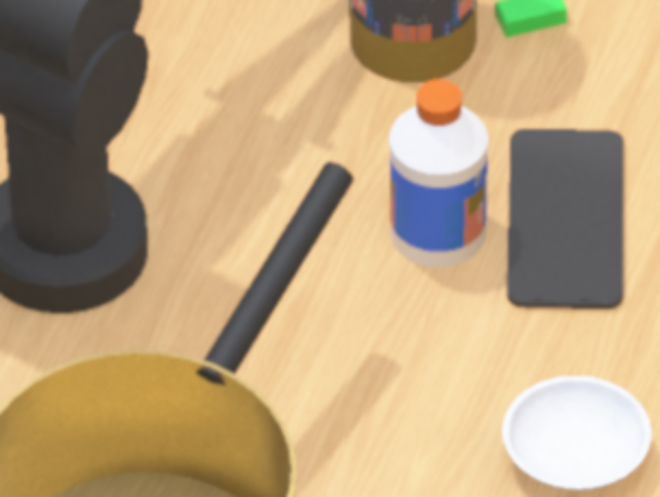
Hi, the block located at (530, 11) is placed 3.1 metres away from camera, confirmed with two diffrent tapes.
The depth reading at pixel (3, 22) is 2.84 metres.
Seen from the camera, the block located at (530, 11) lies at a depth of 3.1 metres.
